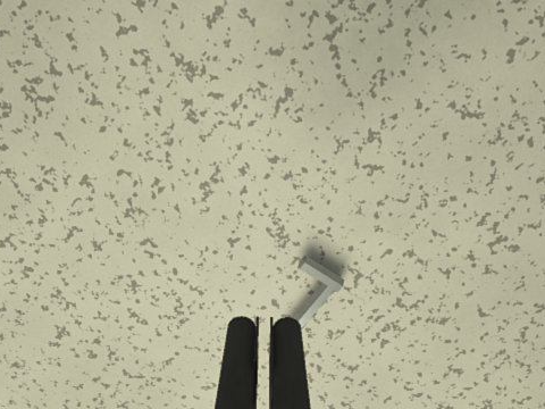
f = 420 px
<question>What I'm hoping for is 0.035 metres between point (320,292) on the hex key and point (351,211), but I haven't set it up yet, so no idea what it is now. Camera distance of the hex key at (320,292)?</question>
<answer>About 0.153 metres.</answer>
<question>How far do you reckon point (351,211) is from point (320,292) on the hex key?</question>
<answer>Estimated: 0.032 metres.</answer>
